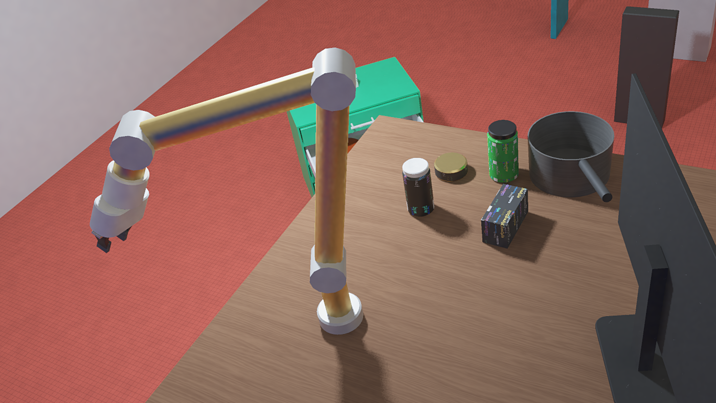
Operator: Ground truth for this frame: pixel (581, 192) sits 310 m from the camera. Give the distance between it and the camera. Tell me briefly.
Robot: 310 m can't be right. It looks like about 1.76 m.
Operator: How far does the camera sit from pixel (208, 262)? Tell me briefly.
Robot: 3.08 m.
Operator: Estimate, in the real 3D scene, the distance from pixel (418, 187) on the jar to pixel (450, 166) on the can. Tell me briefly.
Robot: roughly 0.18 m
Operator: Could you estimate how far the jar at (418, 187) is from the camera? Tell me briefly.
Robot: Roughly 1.74 m from the viewpoint.
